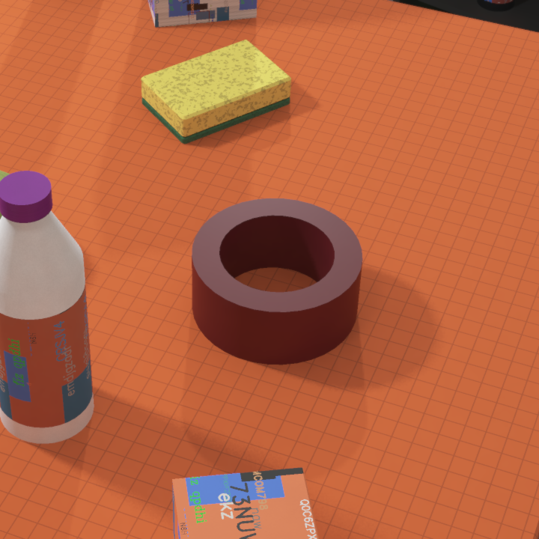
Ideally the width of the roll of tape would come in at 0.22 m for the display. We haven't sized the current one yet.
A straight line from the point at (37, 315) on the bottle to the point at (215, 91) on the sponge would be 0.361 m long.
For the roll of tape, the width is 0.109 m.
